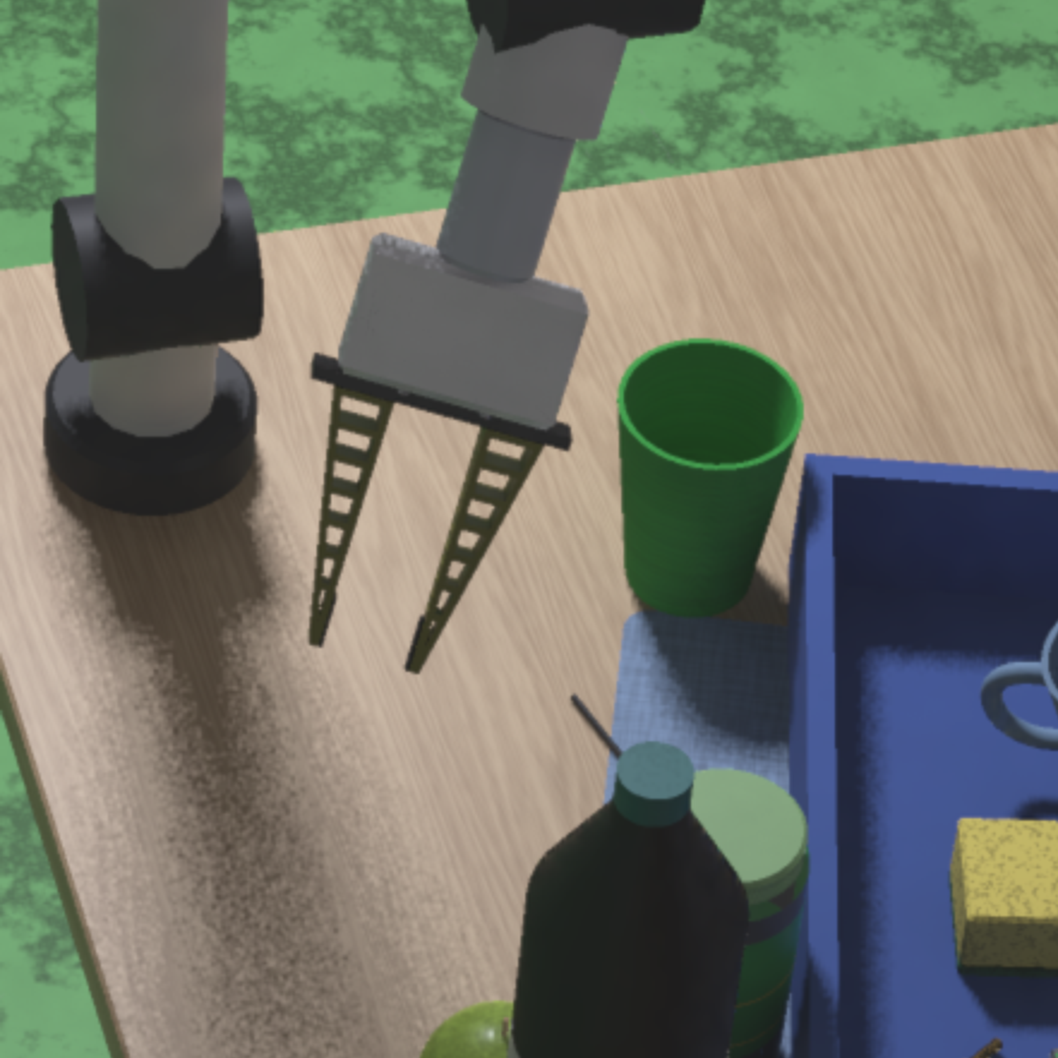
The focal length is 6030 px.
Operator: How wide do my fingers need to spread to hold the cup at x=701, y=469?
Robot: Approximately 0.07 m.
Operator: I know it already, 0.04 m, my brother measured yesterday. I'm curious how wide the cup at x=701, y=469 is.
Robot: 0.04 m wide.
